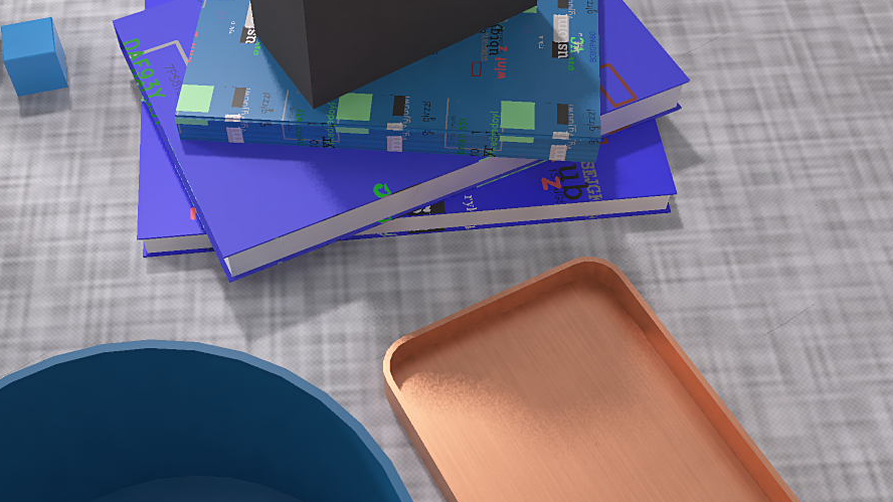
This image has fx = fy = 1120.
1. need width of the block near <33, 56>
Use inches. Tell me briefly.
Close to 1.1 in.
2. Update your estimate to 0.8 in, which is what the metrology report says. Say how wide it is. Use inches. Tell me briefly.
From what you told me, 0.8 in.
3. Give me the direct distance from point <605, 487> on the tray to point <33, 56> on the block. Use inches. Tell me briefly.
9.4 in
